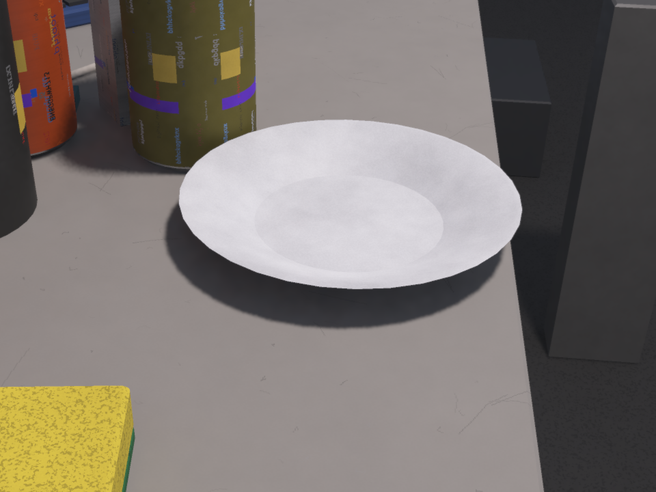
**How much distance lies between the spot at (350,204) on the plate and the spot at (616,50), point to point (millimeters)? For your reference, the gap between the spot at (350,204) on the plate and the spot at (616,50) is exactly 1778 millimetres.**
1778 millimetres

